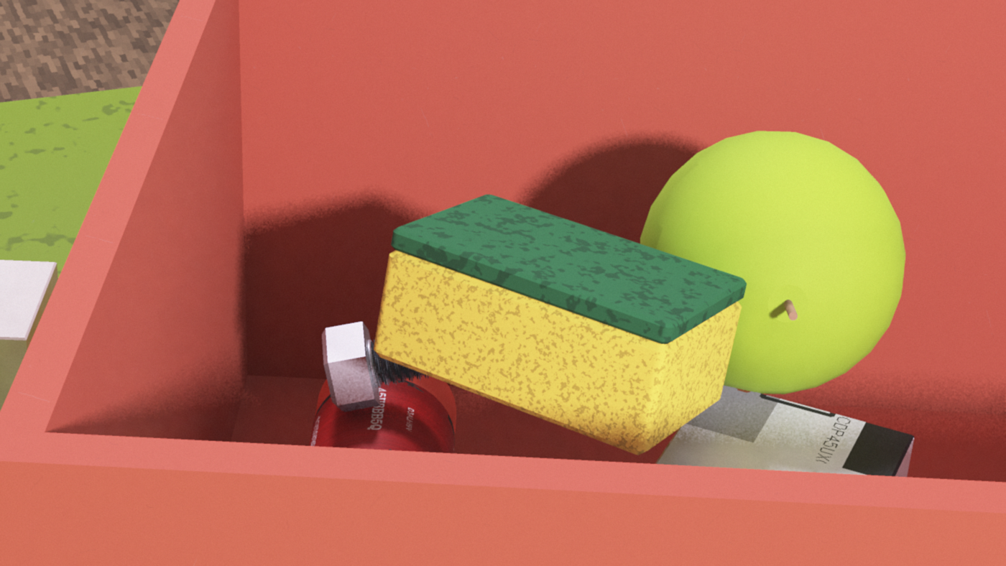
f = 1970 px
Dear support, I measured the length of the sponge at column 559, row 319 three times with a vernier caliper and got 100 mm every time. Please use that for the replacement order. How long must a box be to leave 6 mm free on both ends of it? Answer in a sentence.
Going by the figure you gave, it's 112 mm.
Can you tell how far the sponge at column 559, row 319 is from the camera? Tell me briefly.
521 mm.
